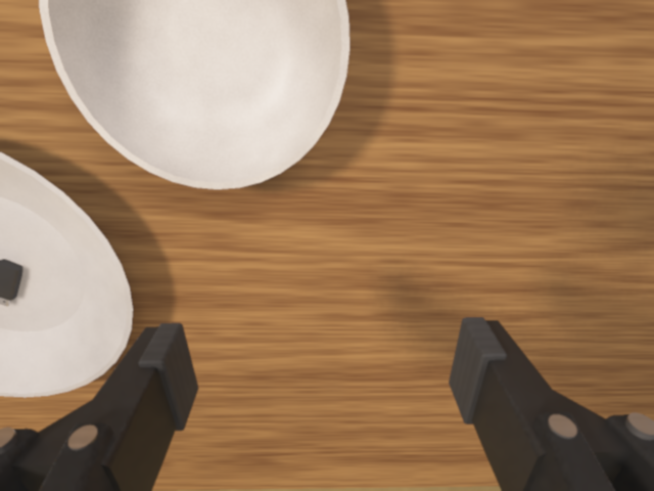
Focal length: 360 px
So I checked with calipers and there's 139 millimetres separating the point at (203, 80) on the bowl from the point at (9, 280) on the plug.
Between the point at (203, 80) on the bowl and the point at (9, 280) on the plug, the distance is 139 millimetres.
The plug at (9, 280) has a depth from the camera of 179 millimetres.
